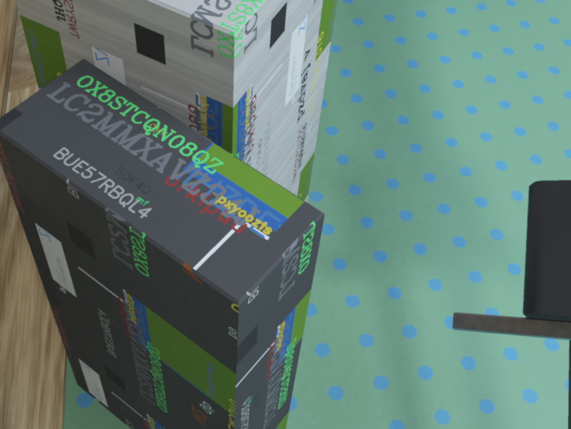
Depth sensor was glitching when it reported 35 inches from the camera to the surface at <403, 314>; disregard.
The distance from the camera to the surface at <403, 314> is 16 inches.
